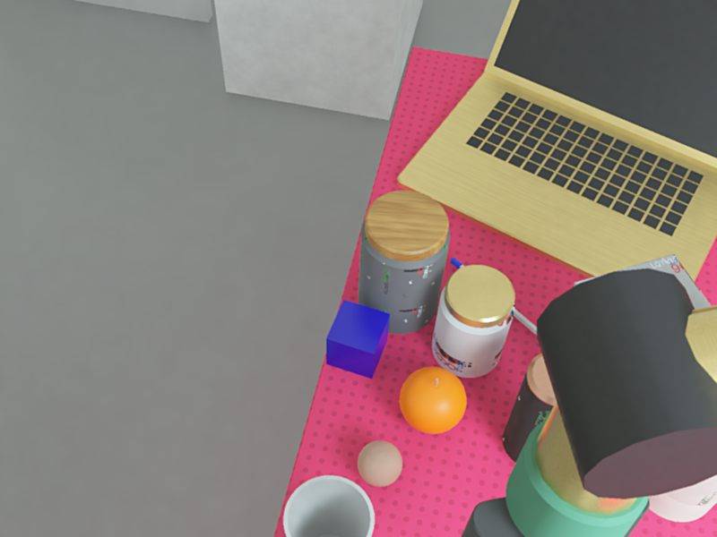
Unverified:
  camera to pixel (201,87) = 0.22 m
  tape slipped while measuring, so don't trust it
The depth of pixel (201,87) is 2.079 m.
